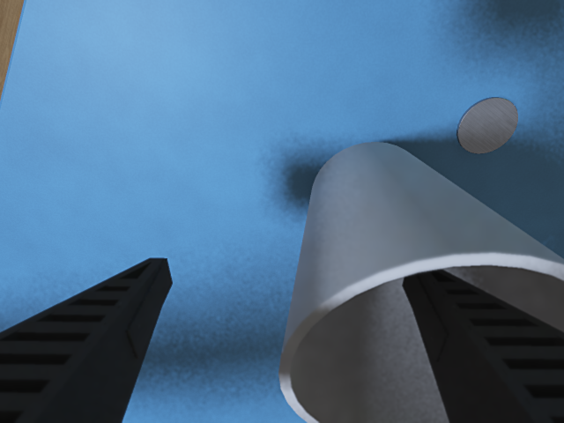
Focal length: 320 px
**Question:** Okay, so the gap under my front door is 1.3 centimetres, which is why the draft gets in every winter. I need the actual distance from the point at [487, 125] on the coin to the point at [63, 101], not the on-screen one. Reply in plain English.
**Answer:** 19.4 centimetres or so.

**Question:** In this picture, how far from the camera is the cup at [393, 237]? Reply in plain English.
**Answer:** Roughly 7.4 centimetres from the viewpoint.

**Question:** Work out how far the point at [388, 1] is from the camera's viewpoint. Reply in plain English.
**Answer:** It's about 12.2 centimetres away.

